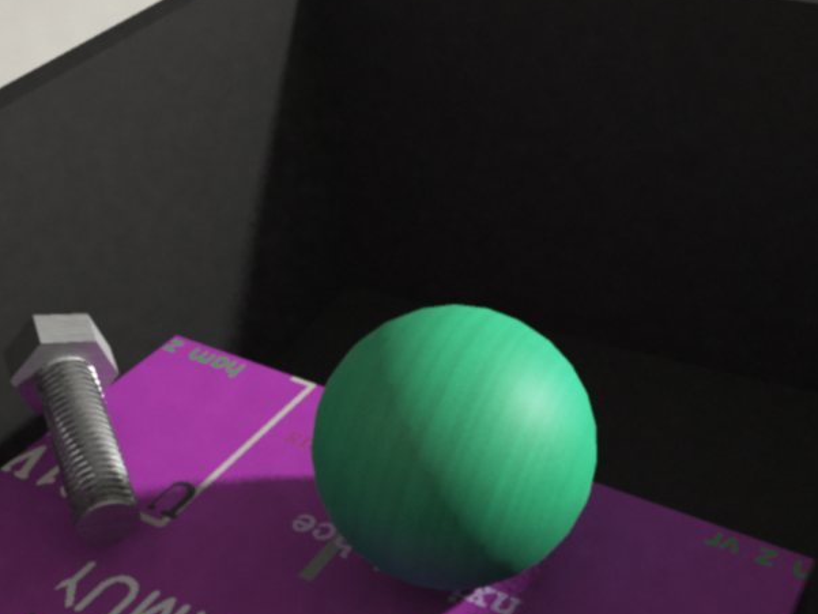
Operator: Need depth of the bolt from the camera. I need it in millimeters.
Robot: 307
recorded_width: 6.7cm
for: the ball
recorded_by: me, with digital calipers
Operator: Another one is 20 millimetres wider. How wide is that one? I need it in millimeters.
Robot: 87
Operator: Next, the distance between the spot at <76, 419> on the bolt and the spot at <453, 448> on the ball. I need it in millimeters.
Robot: 128
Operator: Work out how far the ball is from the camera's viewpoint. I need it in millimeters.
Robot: 258
